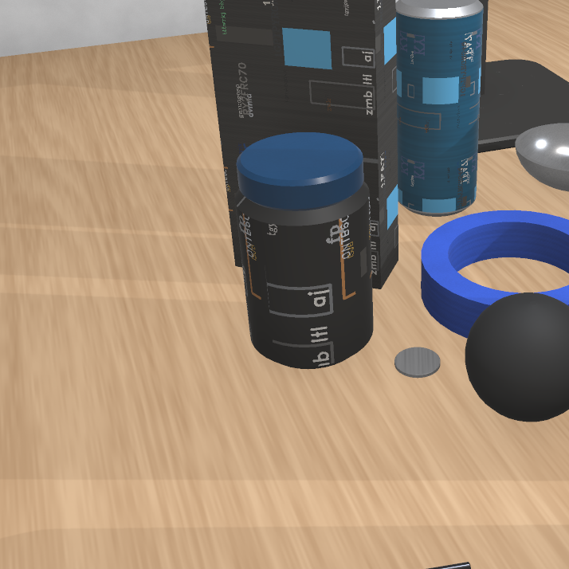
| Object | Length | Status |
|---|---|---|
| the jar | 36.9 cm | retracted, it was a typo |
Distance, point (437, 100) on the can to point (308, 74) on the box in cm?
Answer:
Approx. 10.8 cm
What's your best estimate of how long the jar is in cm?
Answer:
Approx. 11.3 cm
